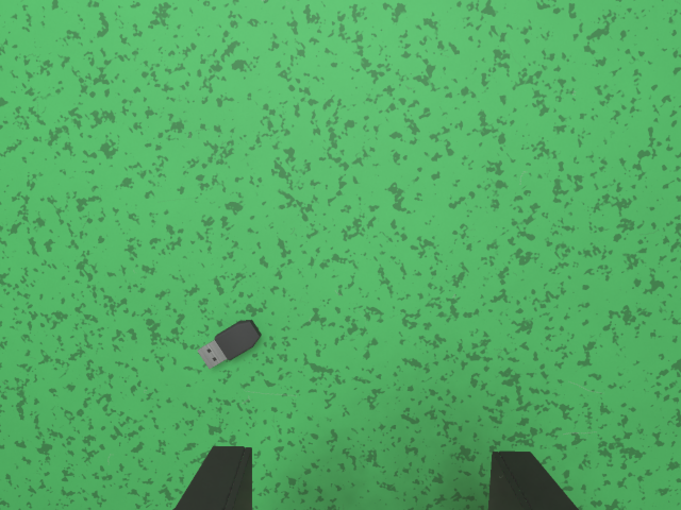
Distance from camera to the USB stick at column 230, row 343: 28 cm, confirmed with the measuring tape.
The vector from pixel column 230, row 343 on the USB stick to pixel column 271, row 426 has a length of 5.4 cm.
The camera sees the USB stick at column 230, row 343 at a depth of 28 cm.
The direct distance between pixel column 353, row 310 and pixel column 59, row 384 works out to 17 cm.
